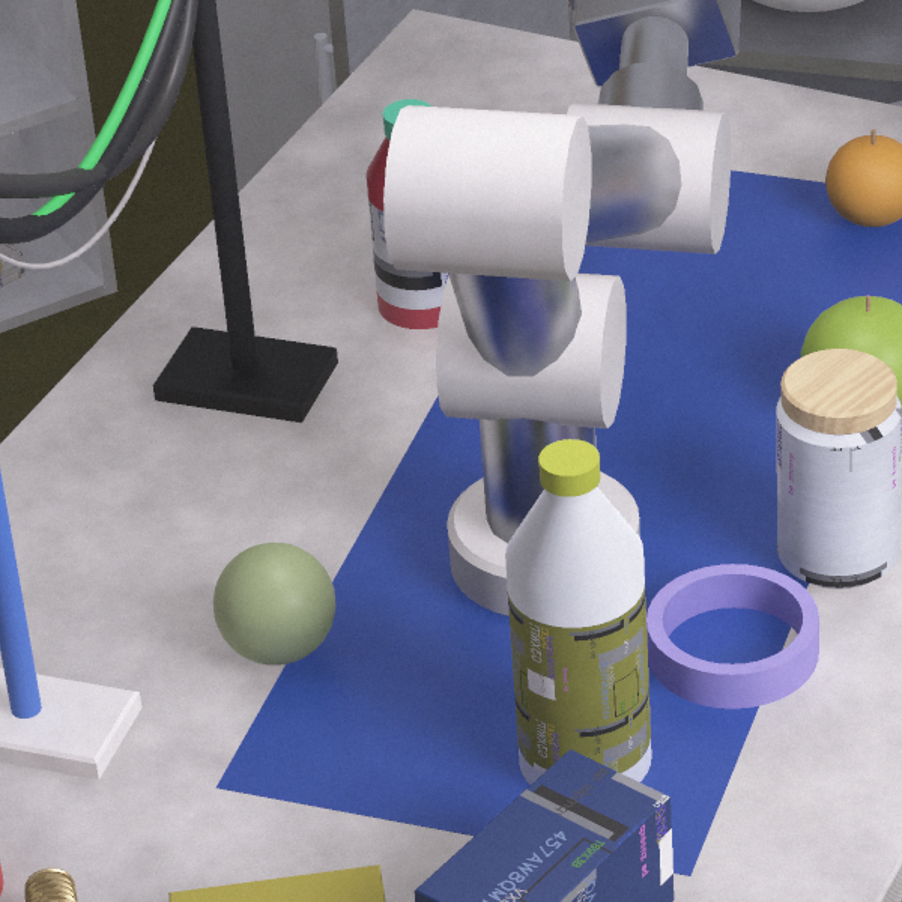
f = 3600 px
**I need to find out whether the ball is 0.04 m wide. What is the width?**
About 0.06 m

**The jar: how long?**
About 0.13 m

